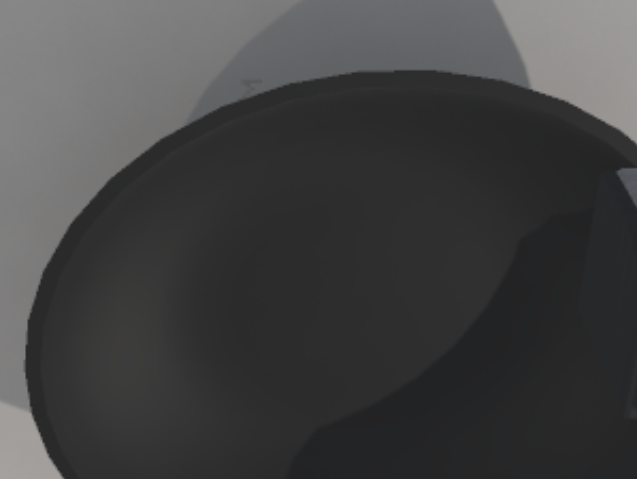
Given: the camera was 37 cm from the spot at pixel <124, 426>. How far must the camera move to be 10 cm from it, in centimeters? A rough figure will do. 27 cm.
